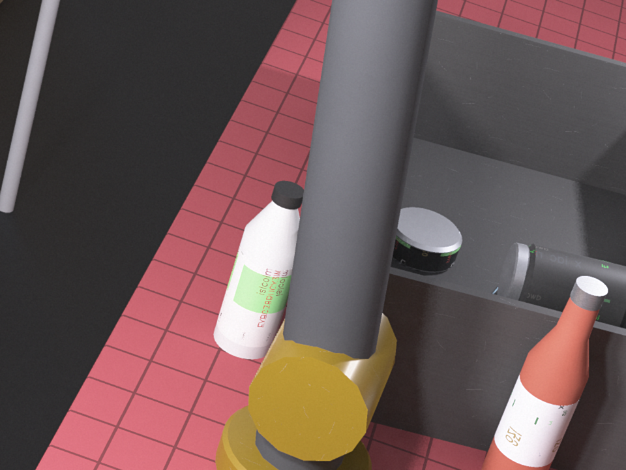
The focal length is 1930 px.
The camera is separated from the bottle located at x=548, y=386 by 1.77m.
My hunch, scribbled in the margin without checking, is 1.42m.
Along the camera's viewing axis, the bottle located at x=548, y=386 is 1.77m out.
